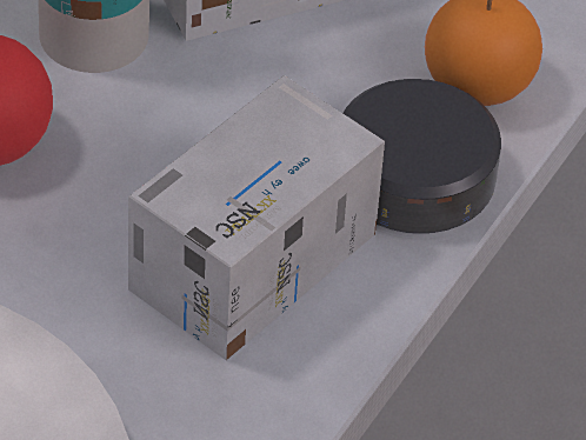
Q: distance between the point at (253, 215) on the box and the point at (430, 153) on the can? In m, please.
It comes to 0.13m.
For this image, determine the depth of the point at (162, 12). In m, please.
Maybe 1.57m.
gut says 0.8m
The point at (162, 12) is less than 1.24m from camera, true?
nope
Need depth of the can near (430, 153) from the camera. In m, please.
About 1.46m from the camera.
